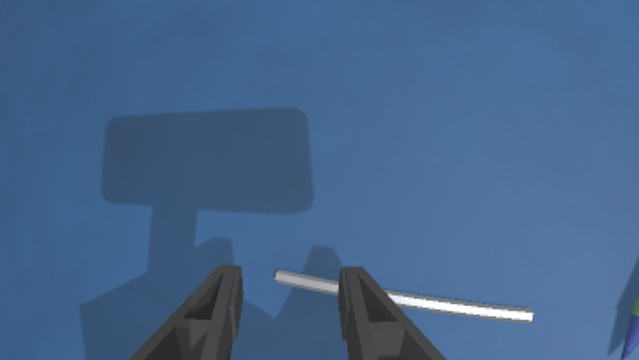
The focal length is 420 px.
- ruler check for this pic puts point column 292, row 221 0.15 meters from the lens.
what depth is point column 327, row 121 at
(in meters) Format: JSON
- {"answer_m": 0.156}
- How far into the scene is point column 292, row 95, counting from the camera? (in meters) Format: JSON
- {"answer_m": 0.163}
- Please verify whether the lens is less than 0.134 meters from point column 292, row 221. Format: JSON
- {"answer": false}
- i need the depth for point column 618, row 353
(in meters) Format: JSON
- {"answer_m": 0.106}
